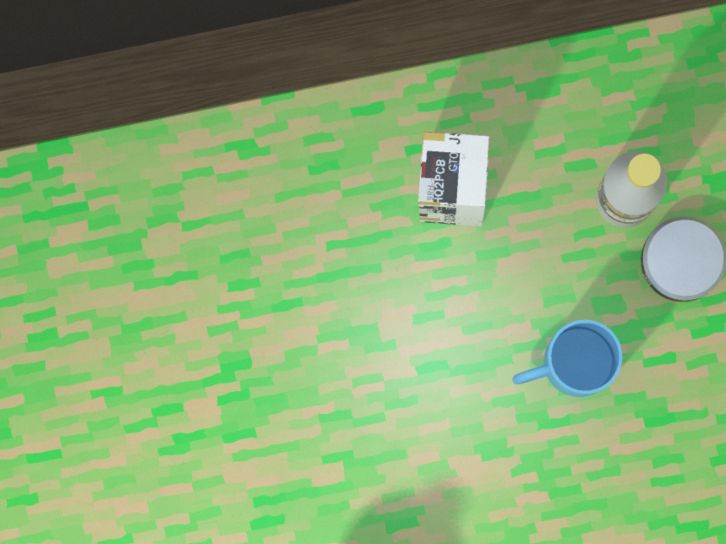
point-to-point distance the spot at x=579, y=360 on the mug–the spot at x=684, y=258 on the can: 0.15 meters
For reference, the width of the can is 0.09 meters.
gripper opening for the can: 0.09 meters
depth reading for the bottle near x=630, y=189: 2.34 meters
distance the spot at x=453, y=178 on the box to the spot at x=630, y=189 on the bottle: 0.18 meters
